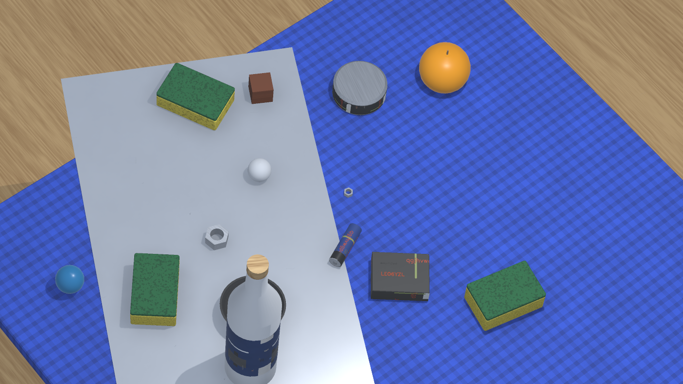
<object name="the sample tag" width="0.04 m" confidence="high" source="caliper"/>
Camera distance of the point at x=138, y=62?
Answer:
roughly 4.49 m
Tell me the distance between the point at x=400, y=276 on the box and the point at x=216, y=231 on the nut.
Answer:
roughly 0.29 m
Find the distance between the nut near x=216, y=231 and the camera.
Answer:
roughly 3.59 m
